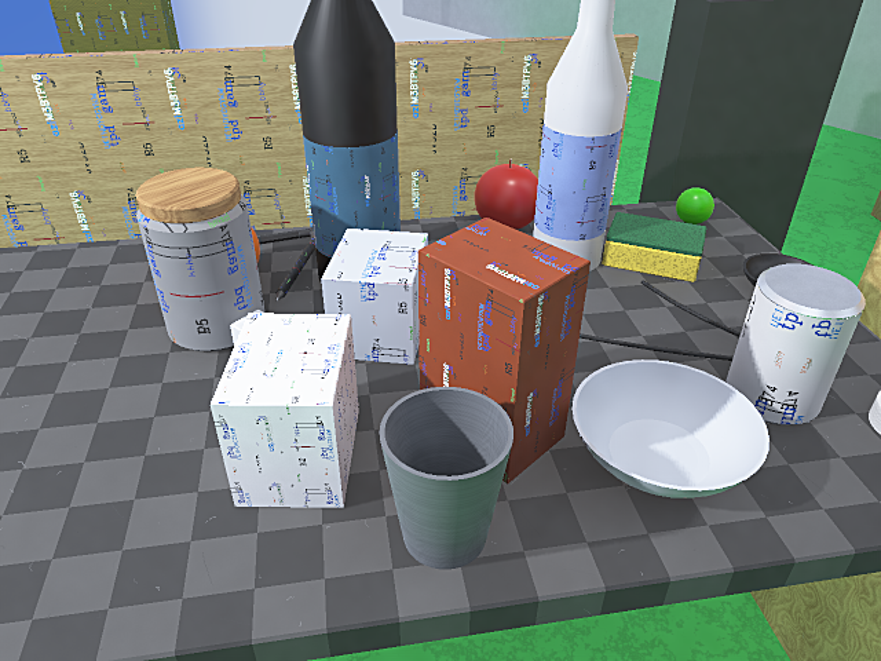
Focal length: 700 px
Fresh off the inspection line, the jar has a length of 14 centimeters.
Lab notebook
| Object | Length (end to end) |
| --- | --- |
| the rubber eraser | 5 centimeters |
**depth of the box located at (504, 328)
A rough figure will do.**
around 39 centimeters

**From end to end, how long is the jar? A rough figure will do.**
14 centimeters

